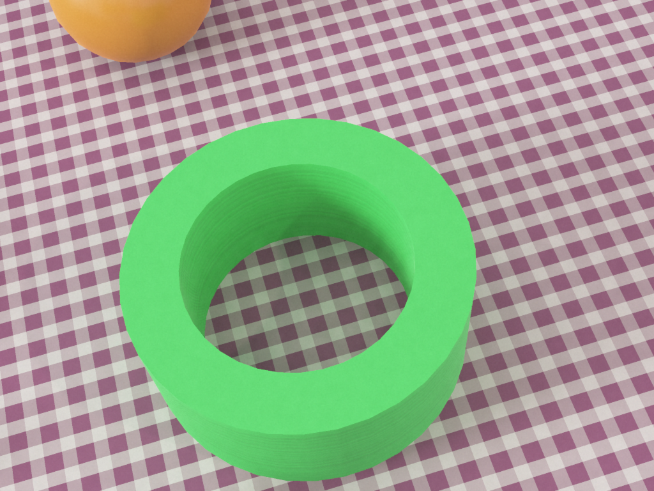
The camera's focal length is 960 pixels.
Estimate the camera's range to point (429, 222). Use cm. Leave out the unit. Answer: 31.2
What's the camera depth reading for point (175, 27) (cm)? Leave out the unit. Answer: 38.4
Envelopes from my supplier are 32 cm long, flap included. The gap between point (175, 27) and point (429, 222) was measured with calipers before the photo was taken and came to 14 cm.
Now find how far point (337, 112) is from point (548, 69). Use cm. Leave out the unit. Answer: 8.8
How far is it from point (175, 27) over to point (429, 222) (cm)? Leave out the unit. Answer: 14
